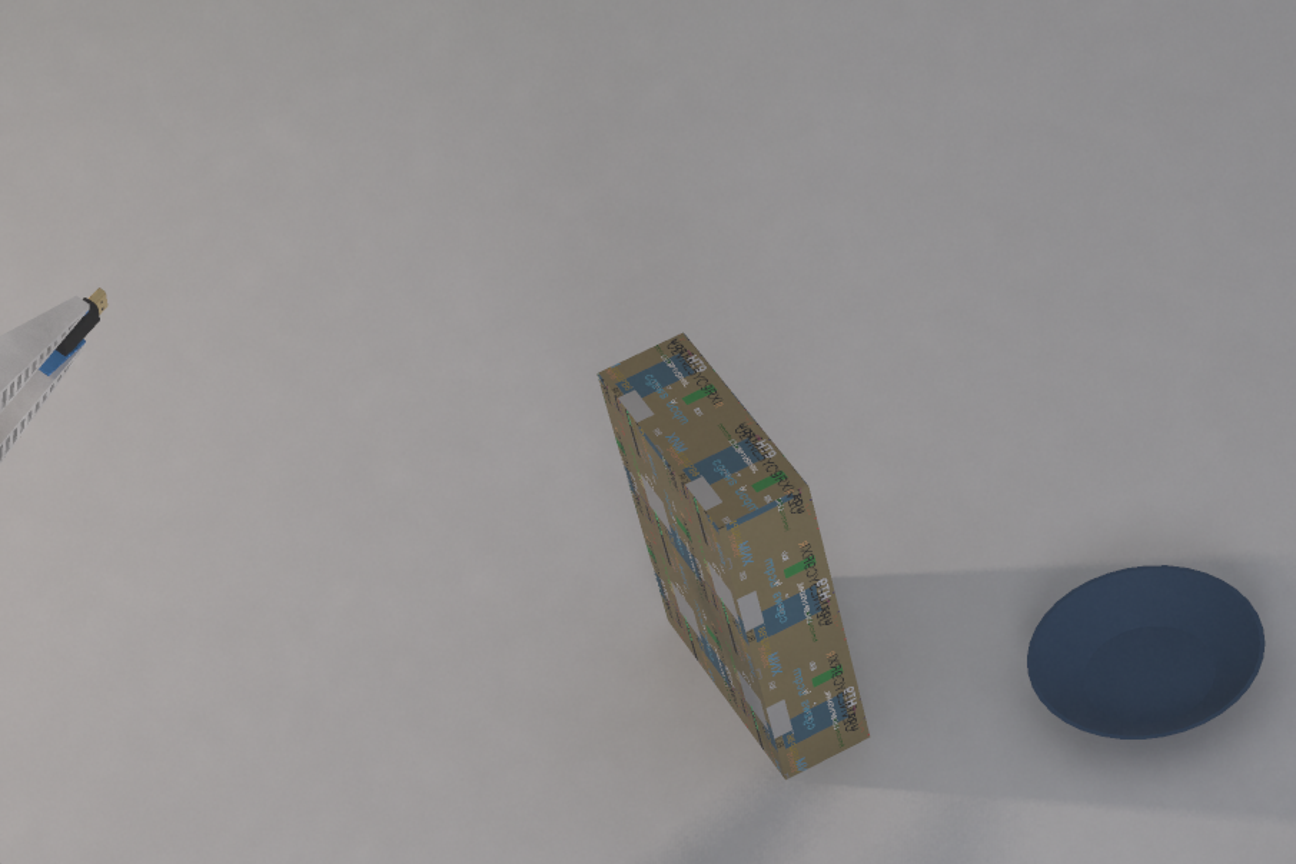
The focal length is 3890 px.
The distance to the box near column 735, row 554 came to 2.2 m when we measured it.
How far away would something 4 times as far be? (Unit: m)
Going by the figure you gave, it's 8.8 m.
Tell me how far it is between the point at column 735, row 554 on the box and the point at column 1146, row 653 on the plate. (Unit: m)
It comes to 0.29 m.
